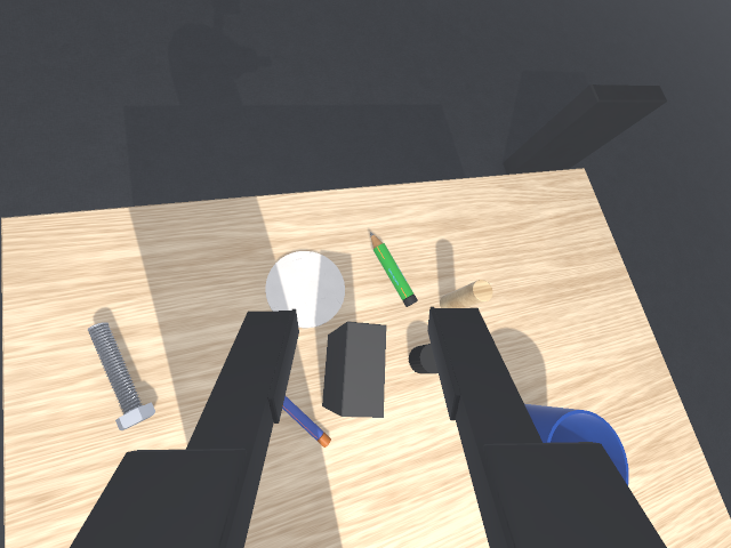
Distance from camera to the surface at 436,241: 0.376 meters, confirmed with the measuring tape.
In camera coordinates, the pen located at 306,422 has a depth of 0.284 meters.
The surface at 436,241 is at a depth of 0.376 meters.
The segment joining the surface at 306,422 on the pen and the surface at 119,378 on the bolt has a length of 0.142 meters.
